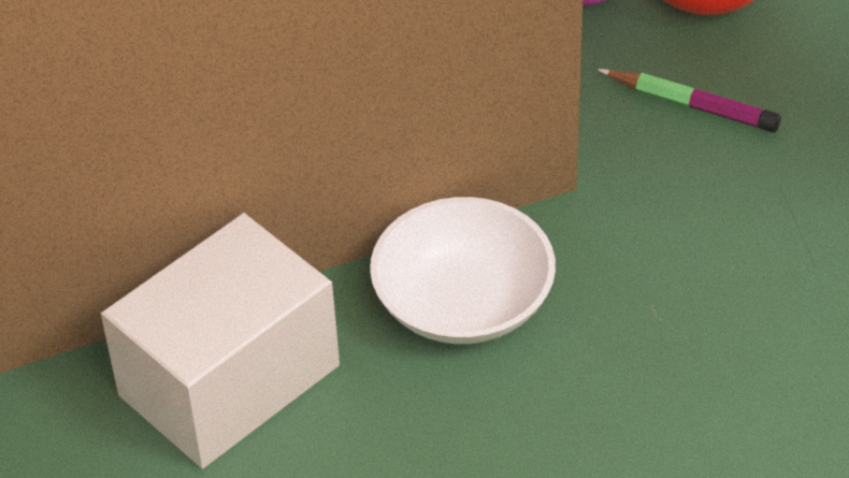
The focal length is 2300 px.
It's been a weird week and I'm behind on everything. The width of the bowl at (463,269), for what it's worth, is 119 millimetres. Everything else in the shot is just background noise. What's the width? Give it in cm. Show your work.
Actual span = 11.9 cm (given)
There's nothing to calculate: the width is 11.9 cm.
